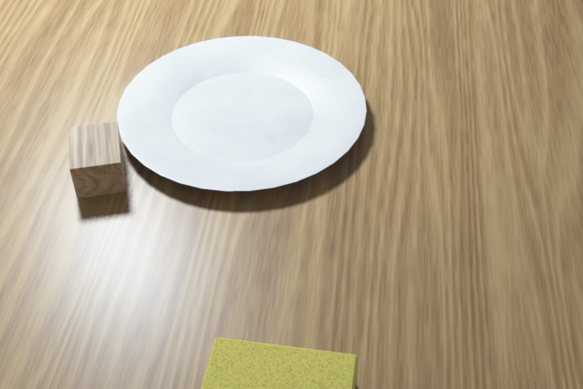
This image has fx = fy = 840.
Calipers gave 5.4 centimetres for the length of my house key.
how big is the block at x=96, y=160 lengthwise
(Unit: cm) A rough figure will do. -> 7 centimetres
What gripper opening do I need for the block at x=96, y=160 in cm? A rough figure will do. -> 5 centimetres
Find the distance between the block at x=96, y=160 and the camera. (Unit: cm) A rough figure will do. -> 76 centimetres
